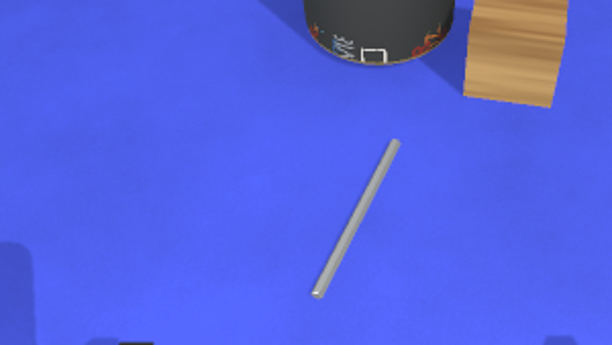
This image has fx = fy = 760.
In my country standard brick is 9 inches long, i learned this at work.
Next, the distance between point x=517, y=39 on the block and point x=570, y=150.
1.5 inches

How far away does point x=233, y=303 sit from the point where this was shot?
8.2 inches

